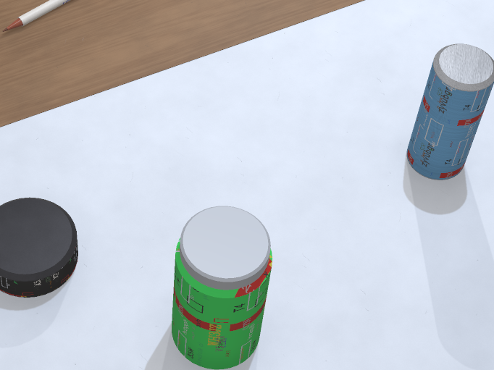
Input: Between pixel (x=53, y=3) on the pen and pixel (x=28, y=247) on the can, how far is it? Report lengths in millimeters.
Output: 313 mm
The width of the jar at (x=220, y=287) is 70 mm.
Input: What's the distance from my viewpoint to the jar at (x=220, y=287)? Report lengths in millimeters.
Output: 874 mm
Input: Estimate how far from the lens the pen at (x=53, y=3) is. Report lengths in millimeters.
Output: 1220 mm
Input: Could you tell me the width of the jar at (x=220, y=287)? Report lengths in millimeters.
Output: 70 mm
